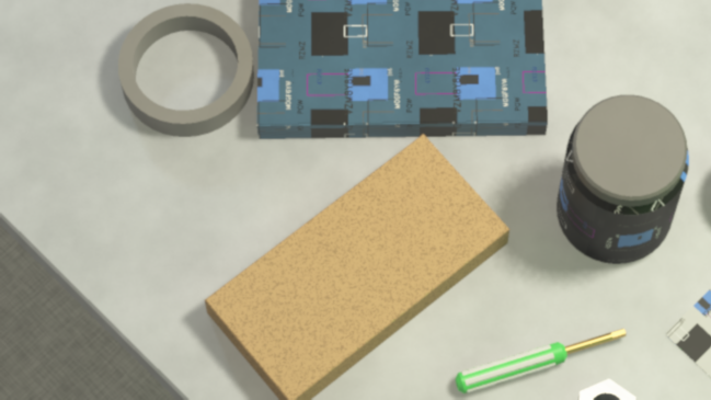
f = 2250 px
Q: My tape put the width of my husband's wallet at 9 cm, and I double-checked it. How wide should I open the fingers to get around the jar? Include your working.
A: Distance ≈ 153.5 cm
Edge pixels: (563, 164), (680, 193)
Size in pixels = √((680 − 563)² + (193 − 164)²) = 121 px
Actual size = distance × size in pixels ÷ focal length = 153.5 × 121 ÷ 2250 = 8.3 cm
